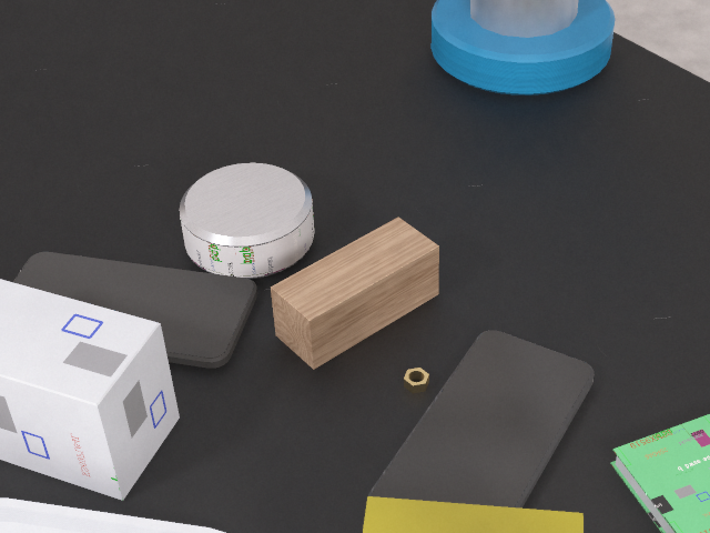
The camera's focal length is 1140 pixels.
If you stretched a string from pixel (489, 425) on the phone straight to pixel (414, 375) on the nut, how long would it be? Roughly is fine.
6 centimeters
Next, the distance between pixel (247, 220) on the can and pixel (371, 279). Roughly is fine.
10 centimeters
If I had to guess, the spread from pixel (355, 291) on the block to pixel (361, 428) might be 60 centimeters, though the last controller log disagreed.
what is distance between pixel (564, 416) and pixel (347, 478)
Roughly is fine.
12 centimeters
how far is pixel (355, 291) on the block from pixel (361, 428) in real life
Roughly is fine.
8 centimeters
